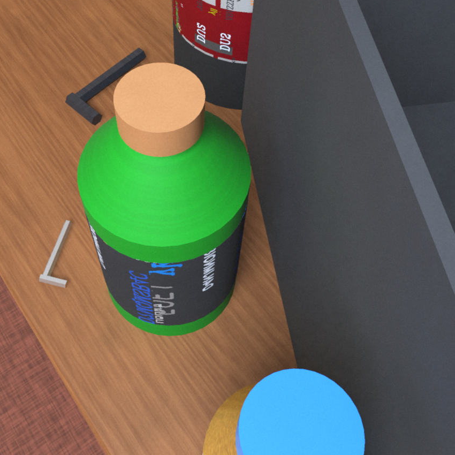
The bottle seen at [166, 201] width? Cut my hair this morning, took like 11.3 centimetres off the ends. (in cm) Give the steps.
Distance from the camera ≈ 23.0 cm
Edge pixels: (87, 222), (250, 174)
Size in pixels = √((250 − 87)² + (222 − 174)²) = 170 px
Focal length ≈ 610 px
True size = distance from the camera × size in pixels ÷ focal length = 23.0 × 170 ÷ 610 = 6.4 cm
